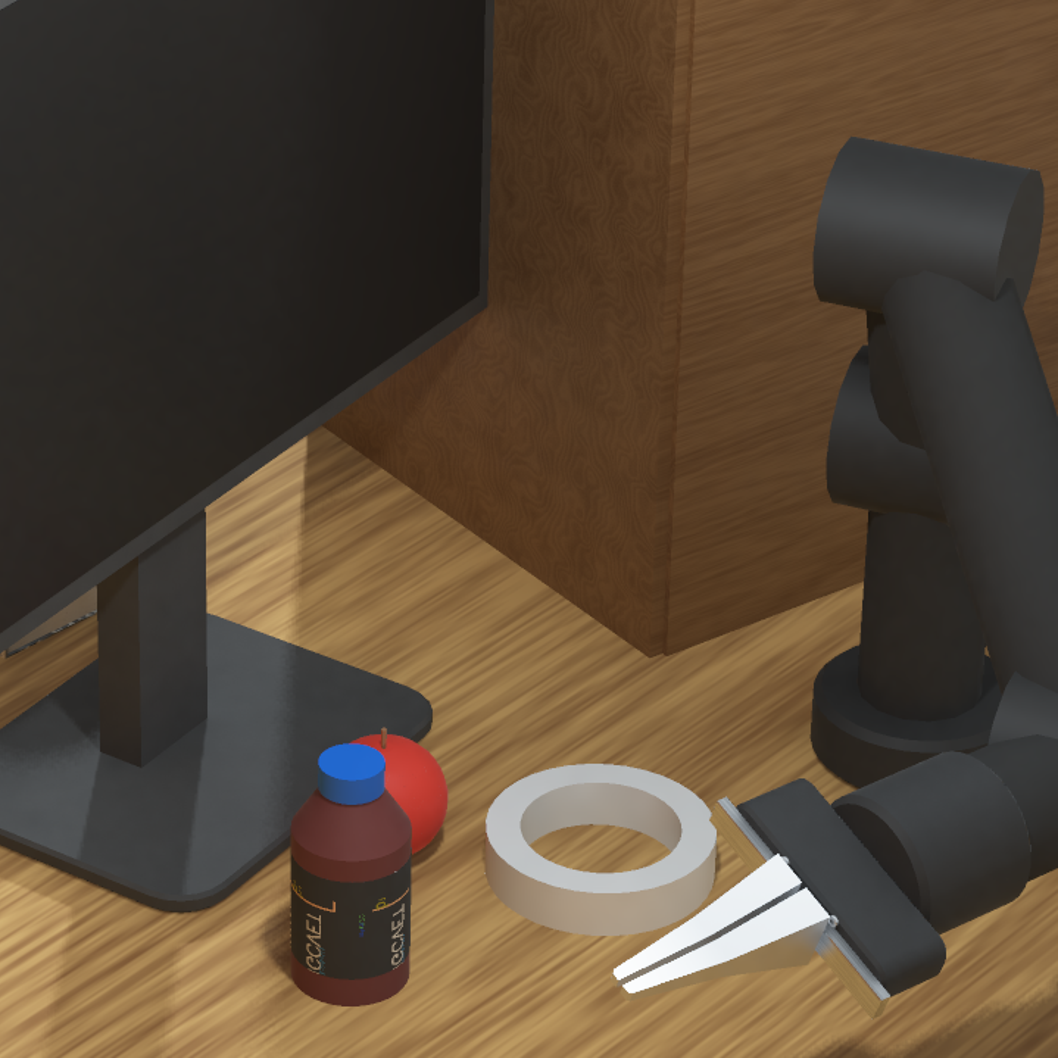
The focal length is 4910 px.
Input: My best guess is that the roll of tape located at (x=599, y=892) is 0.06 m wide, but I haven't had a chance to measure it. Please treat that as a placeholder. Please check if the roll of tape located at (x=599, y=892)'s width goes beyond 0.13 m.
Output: no
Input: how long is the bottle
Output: 0.12 m
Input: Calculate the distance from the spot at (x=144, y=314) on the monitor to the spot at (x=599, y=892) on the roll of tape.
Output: 0.34 m
